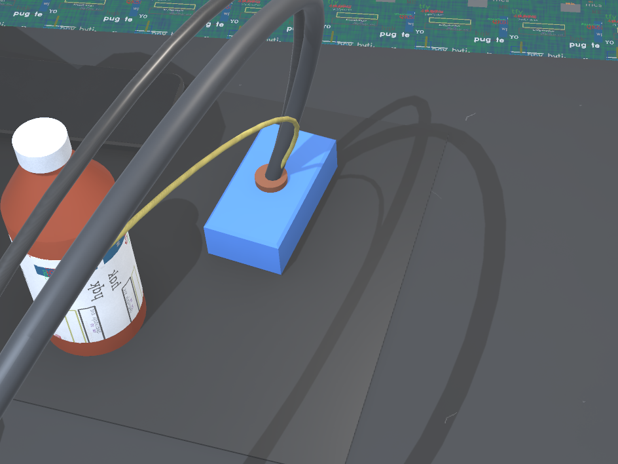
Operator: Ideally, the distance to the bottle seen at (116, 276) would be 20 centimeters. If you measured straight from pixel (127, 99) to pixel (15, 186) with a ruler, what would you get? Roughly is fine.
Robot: The segment joining pixel (127, 99) and pixel (15, 186) has a length of 20 centimeters.
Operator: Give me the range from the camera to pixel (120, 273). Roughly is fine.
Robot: Relative to the camera, pixel (120, 273) sits at a depth of 76 centimeters.
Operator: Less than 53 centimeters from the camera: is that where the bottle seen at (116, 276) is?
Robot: No.
